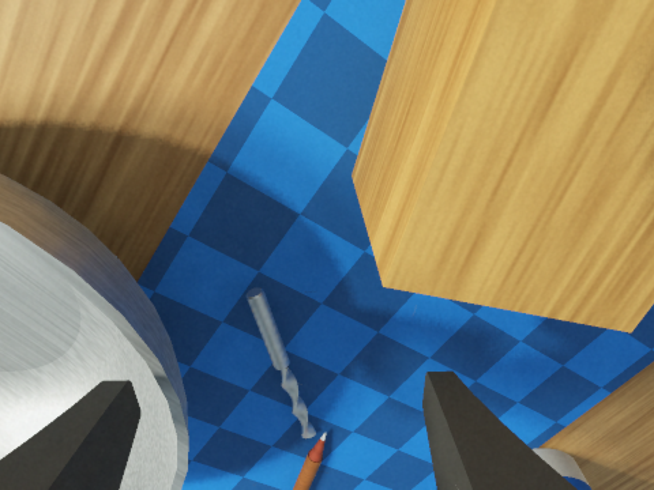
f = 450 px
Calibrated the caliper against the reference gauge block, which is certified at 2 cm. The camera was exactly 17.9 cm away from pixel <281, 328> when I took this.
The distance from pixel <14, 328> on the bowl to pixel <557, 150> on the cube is 18.3 cm.
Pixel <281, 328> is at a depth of 17.9 cm.
